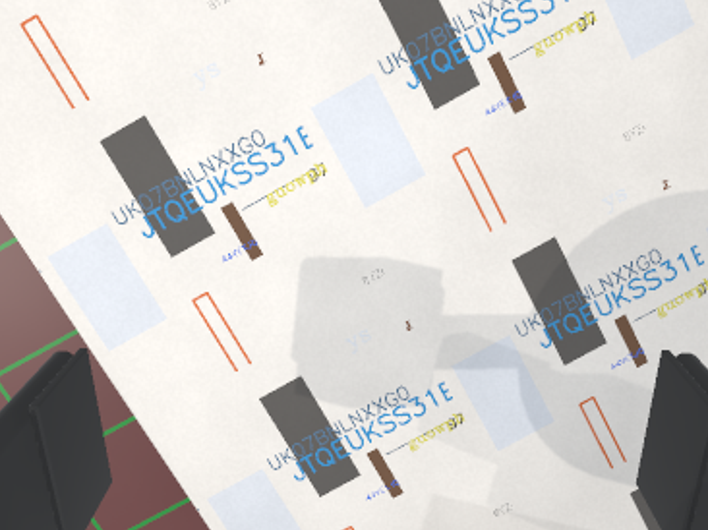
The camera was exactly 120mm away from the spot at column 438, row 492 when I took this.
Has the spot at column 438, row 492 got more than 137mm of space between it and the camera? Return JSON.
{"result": false}
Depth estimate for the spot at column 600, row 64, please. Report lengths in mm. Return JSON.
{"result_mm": 111}
